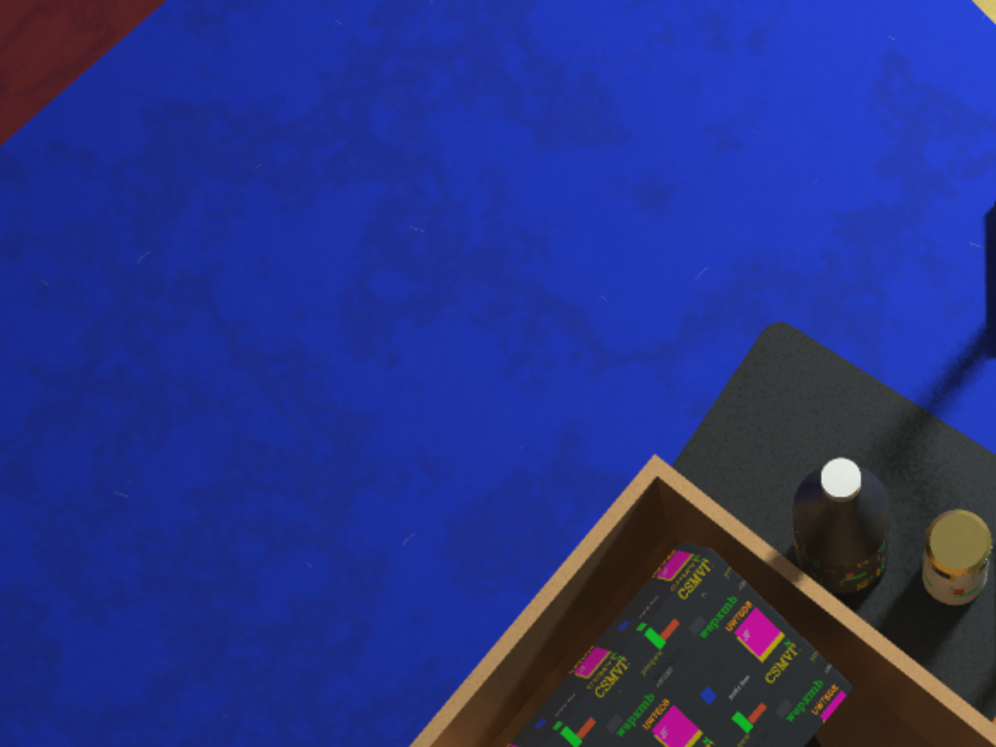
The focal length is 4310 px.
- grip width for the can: 0.05 m
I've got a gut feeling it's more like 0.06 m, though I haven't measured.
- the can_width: 0.05 m
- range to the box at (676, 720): 3.26 m
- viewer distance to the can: 3.41 m
